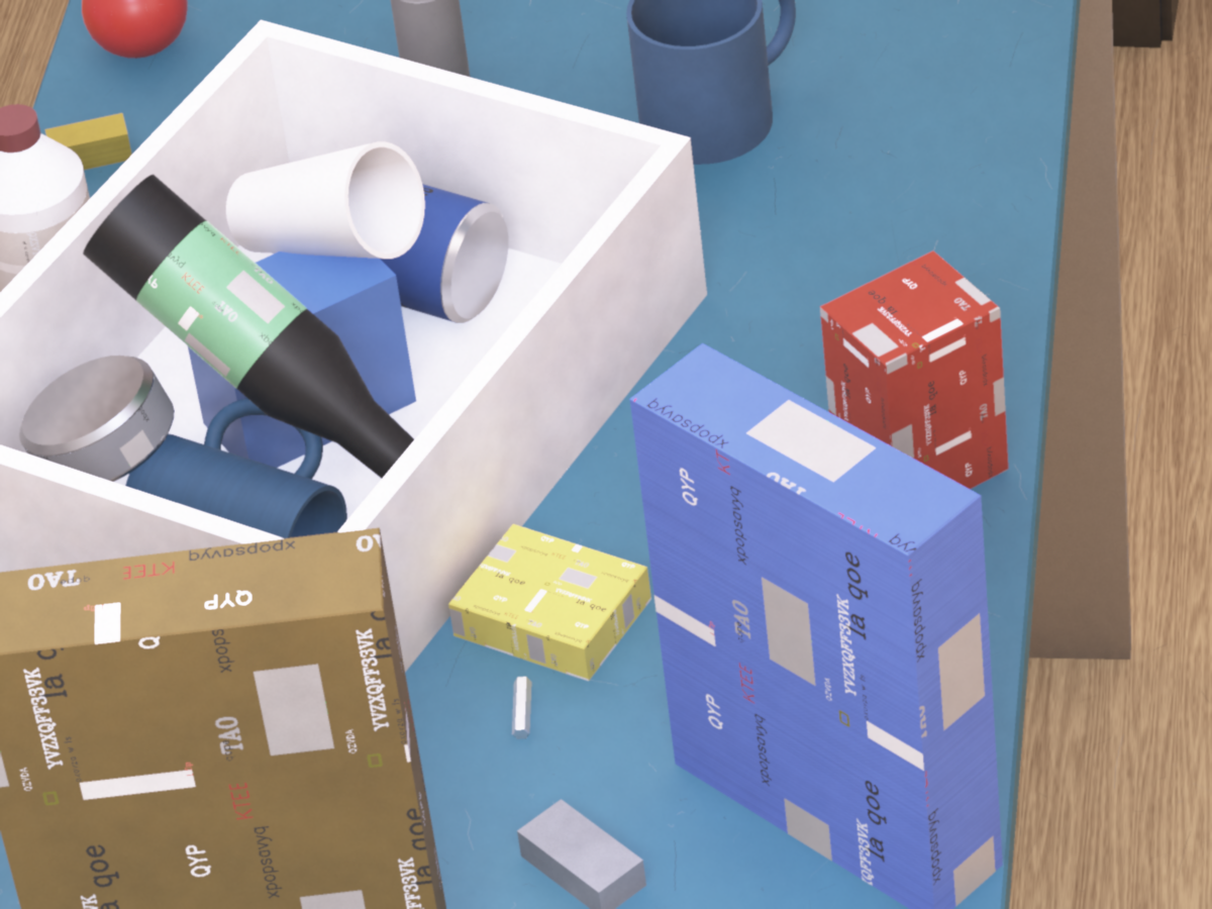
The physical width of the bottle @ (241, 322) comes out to 6 cm.
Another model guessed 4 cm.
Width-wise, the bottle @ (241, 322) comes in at 6 cm.
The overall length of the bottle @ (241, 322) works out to 21 cm.
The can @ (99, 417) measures 8 cm across.
